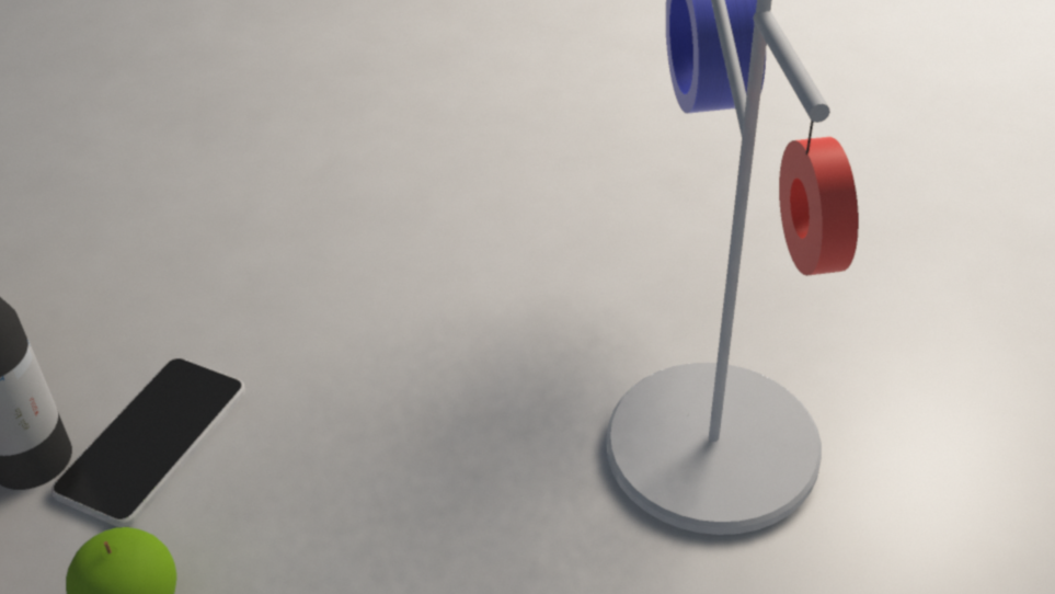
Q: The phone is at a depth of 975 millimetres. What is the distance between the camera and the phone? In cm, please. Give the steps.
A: Depth: about 97.5 cm, as given
Answer: 97.5 cm
